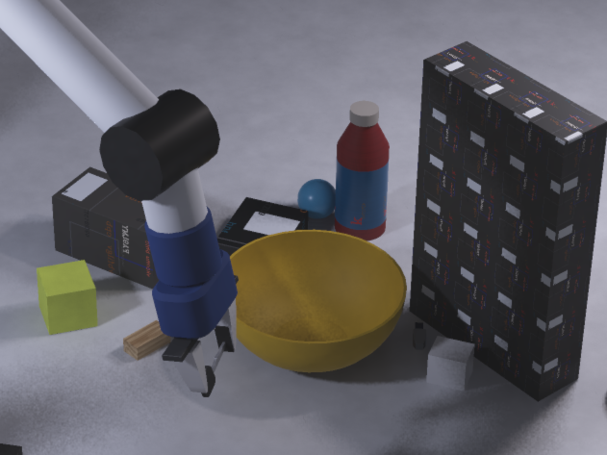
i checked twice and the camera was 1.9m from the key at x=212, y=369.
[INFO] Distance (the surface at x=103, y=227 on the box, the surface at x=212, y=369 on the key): 0.4m.
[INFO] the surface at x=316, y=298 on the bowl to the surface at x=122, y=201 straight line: 0.2m.
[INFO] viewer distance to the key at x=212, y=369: 1.9m.
